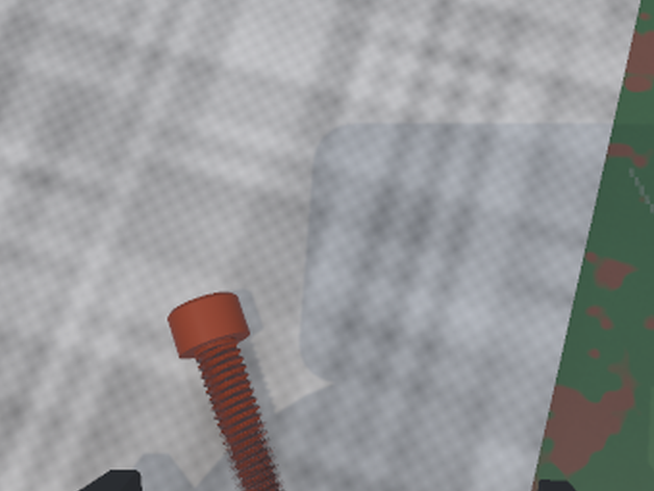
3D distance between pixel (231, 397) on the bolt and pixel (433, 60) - 5.6 centimetres.
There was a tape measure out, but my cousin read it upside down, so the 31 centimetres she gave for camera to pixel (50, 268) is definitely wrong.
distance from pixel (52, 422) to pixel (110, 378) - 0.9 centimetres.
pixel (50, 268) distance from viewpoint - 11.2 centimetres.
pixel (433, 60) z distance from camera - 11.3 centimetres.
